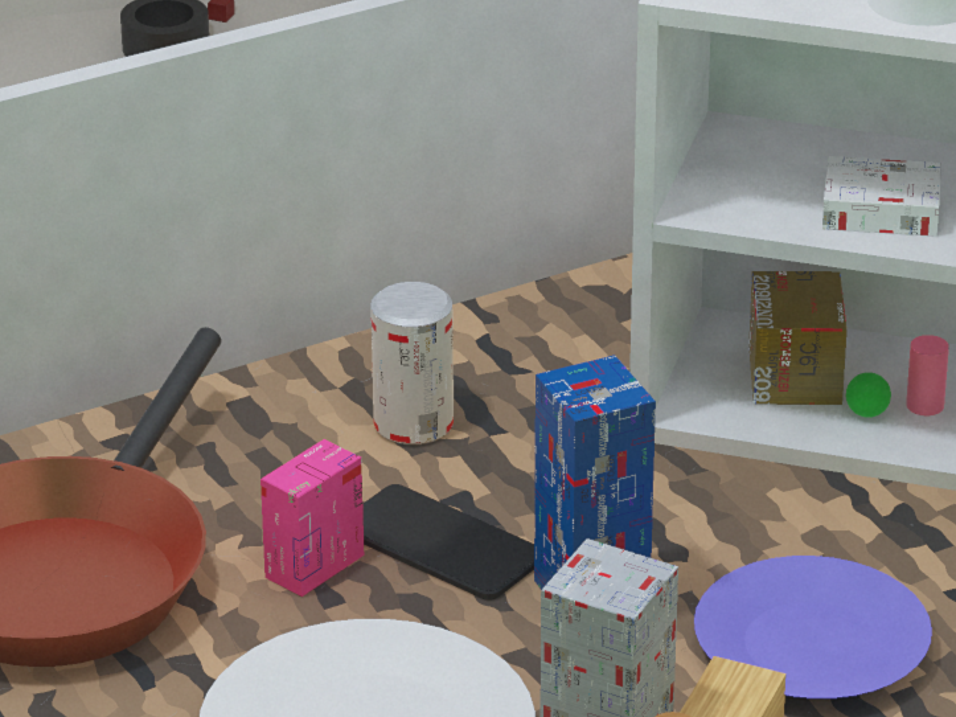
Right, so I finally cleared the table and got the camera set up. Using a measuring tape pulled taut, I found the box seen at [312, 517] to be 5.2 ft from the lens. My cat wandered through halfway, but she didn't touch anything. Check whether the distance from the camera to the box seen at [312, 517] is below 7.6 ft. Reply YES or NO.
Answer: YES
